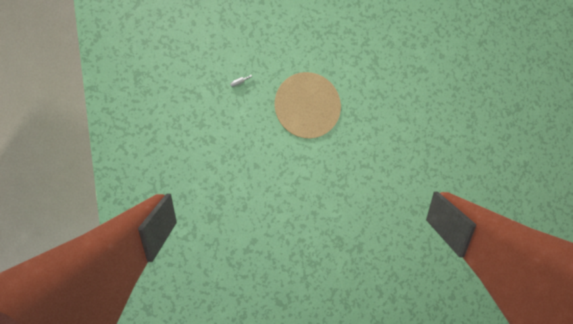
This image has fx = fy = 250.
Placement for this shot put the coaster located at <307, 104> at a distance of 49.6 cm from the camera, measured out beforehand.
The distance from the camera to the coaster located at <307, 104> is 49.6 cm.
